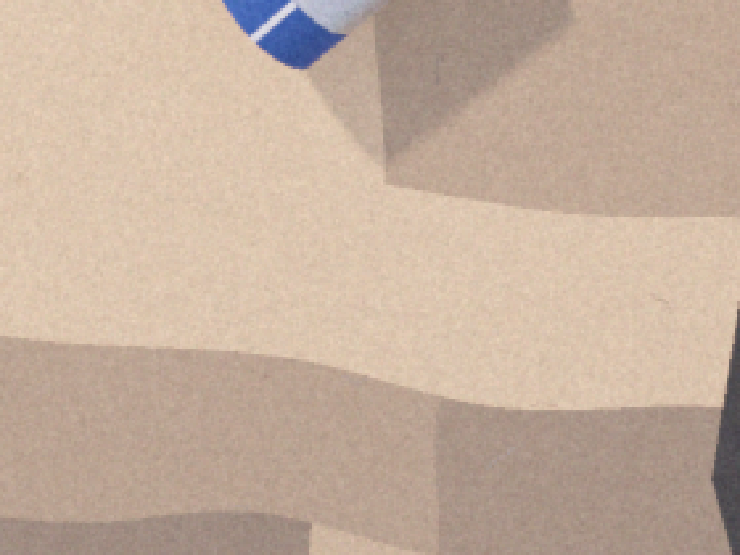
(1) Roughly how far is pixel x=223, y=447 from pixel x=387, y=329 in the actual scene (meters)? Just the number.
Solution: 0.057
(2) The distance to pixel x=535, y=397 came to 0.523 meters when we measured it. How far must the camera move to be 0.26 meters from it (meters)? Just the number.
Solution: 0.263
